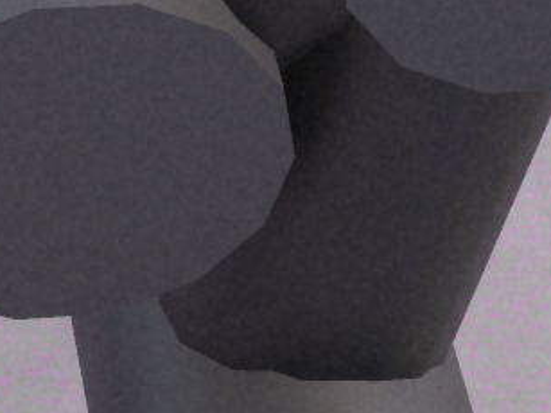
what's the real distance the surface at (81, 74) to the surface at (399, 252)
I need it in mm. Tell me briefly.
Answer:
Straight line: 90mm.
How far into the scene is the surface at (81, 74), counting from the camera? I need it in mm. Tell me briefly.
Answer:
Looks like 552mm.
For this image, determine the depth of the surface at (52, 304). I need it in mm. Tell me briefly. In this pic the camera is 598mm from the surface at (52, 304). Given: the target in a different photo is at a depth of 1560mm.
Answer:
598mm.
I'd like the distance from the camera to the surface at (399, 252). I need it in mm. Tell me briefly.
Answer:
The depth is 607mm.
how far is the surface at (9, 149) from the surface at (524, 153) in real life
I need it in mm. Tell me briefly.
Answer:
It comes to 112mm.
